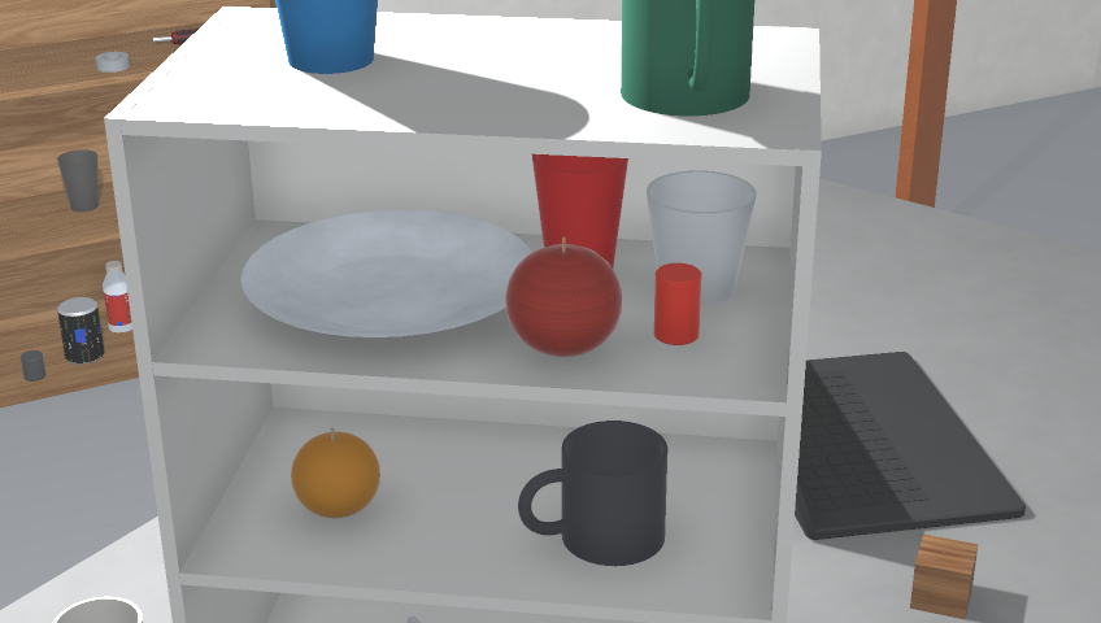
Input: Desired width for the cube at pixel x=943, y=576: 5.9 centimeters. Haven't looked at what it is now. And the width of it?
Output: 4.9 centimeters
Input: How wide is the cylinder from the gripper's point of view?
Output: 3.1 centimeters
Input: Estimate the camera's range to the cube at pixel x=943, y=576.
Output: 145.6 centimeters
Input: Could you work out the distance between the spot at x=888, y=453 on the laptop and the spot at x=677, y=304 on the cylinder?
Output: 62.1 centimeters
